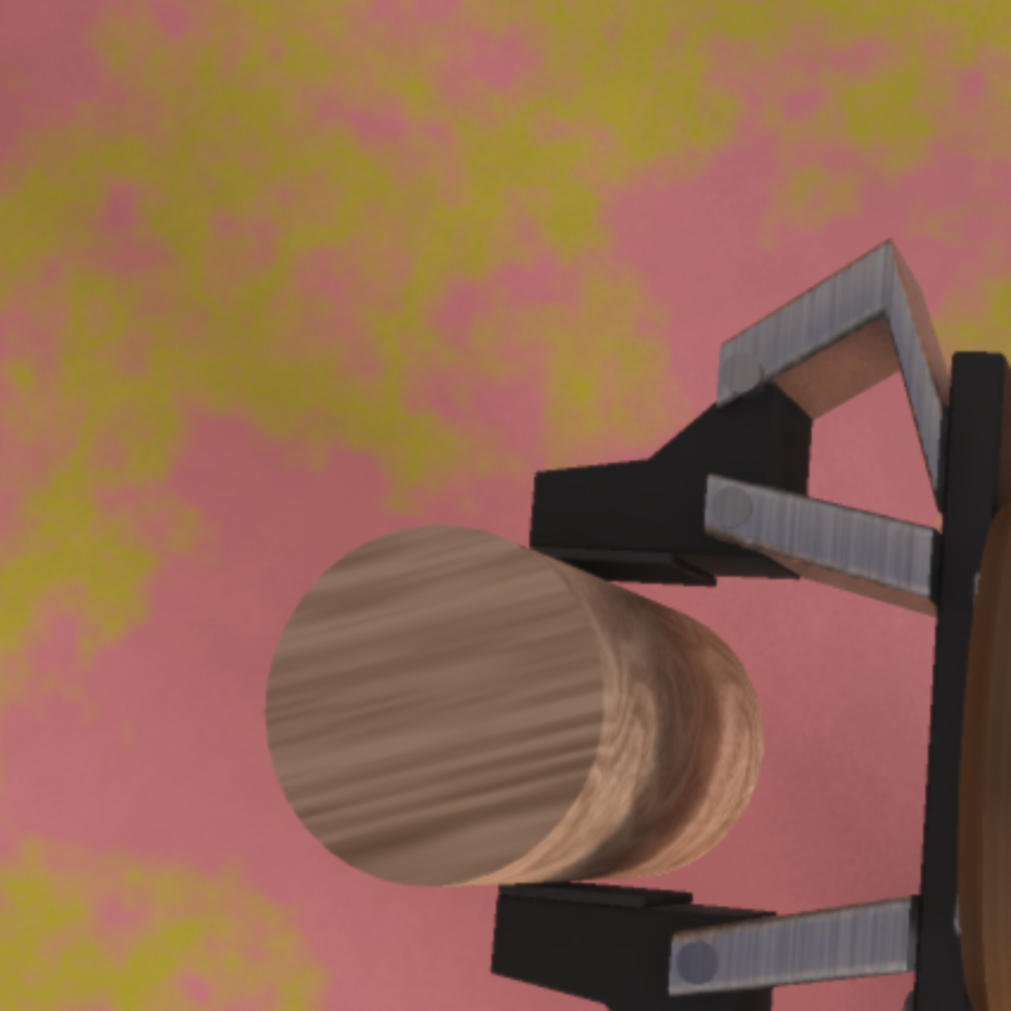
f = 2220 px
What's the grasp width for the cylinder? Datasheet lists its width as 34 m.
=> I think there's been a mix-up: it looks like 34 mm, not 34 m.
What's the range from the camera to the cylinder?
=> 222 mm
